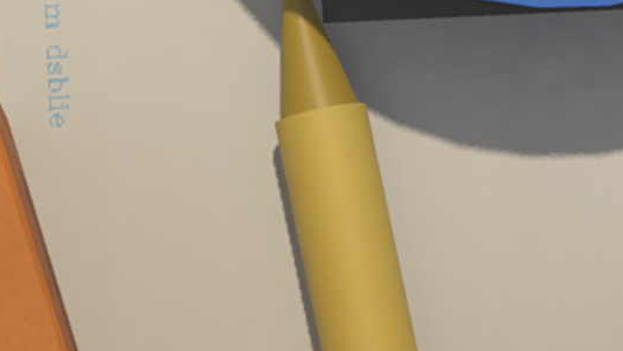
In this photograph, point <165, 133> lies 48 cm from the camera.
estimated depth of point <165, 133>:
48 cm
